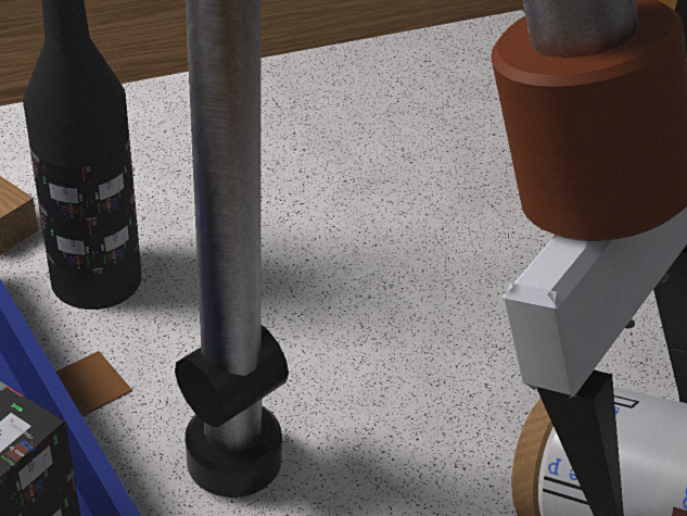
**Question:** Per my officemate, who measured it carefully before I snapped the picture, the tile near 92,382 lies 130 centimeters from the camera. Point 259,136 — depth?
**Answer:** 97.2 centimeters

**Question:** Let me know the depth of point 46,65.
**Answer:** 120.6 centimeters

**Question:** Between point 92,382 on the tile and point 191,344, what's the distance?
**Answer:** 10.8 centimeters

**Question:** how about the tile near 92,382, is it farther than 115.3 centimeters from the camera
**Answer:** yes

